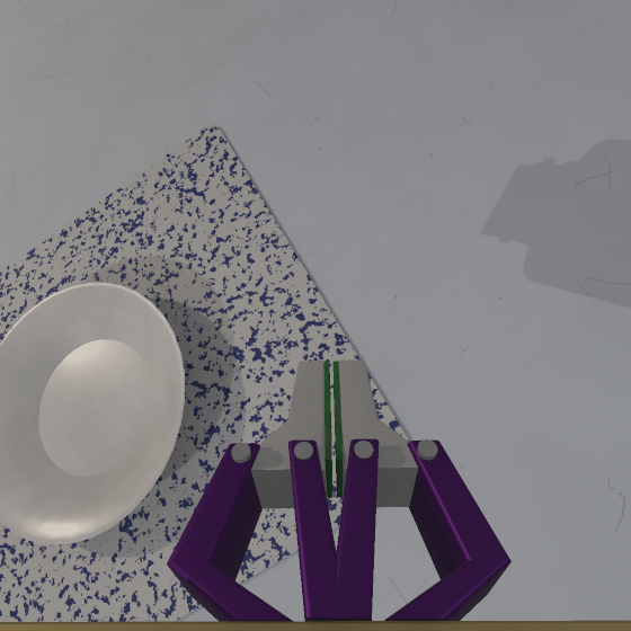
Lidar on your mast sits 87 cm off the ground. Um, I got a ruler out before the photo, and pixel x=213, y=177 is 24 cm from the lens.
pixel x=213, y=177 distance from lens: 24 cm.
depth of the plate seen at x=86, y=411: 22 cm.
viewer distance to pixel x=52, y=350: 23 cm.
